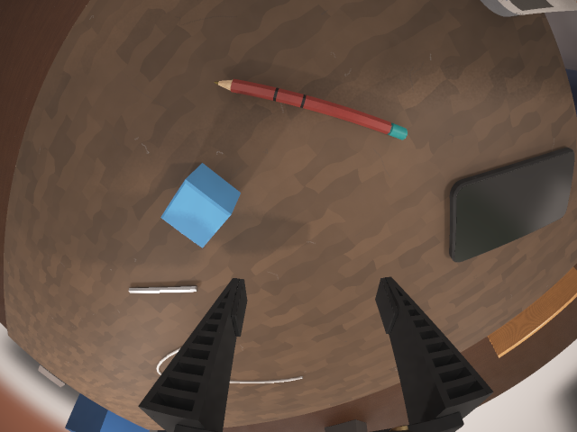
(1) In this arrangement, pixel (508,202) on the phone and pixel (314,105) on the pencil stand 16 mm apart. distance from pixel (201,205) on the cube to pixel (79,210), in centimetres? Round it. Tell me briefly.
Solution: It's about 13 cm.
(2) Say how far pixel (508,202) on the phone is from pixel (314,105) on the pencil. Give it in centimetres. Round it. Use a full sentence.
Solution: Roughly 16 cm. The 16 mm figure must have the wrong number or unit.
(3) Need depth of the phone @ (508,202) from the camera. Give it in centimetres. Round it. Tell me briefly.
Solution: It's about 15 cm away.
